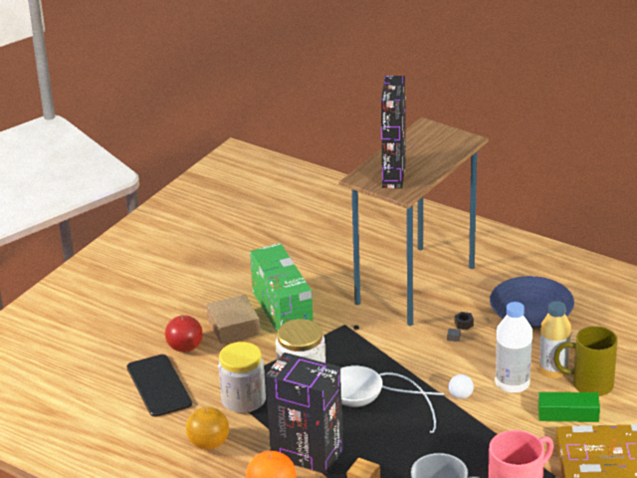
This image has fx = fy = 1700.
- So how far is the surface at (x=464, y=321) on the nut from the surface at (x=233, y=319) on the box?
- 0.4 meters.
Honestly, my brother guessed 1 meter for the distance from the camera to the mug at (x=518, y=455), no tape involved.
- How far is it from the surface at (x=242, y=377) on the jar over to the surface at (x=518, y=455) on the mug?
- 0.5 meters.
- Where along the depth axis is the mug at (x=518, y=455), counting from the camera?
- 2.8 meters.
